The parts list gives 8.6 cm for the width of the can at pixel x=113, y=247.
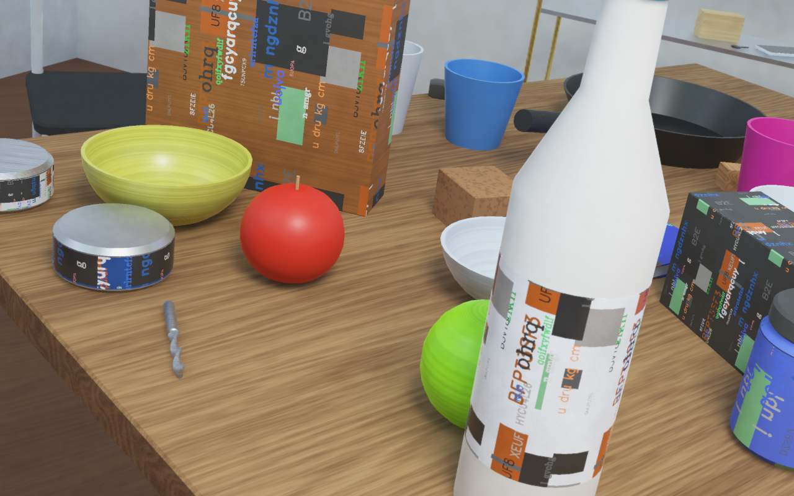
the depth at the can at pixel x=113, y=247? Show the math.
Actual span = 8.6 cm (your figure)
Opposite edges: (53, 248), (173, 248)
Span in pixels = 173 - 53 = 120 px
Focal length ~ 1050 px
Distance from the camera = focal length * actual span / span in pixels = 1050 * 8.6 / 120 = 75.2 cm
